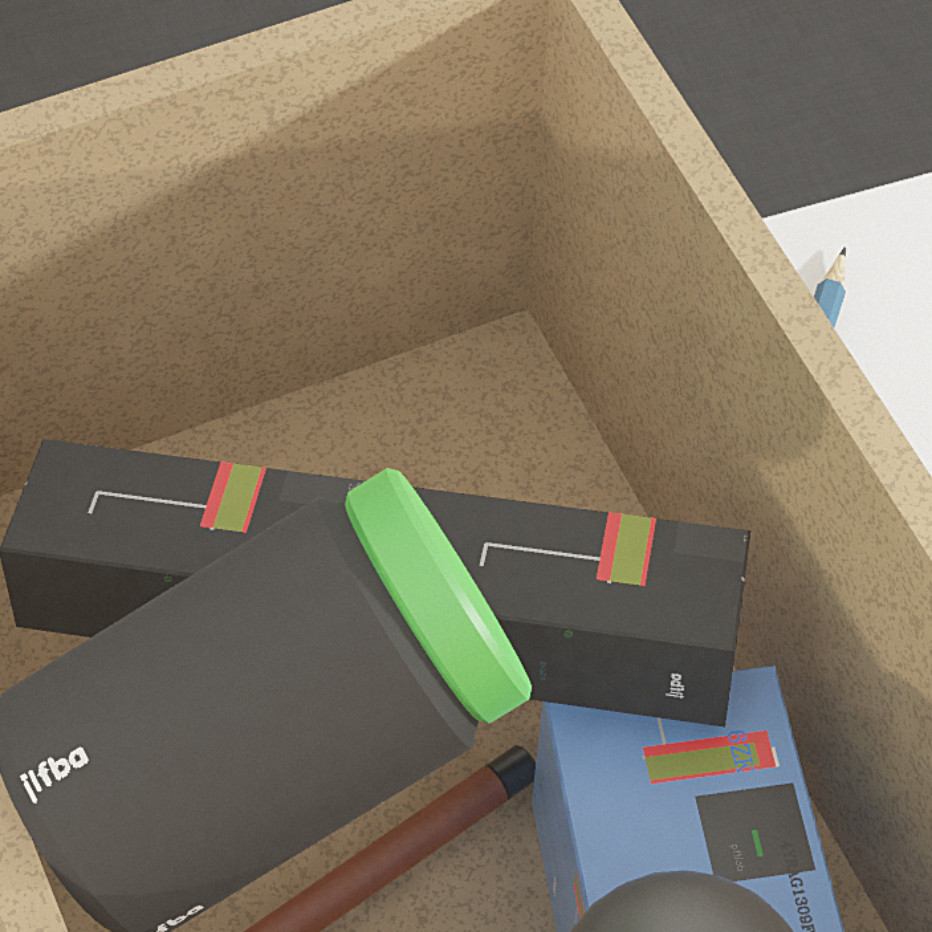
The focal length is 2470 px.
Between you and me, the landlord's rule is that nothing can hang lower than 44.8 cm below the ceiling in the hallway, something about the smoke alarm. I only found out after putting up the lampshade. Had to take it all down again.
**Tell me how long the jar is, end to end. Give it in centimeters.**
~12 cm

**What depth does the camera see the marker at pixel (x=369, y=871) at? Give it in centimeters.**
~74.7 cm

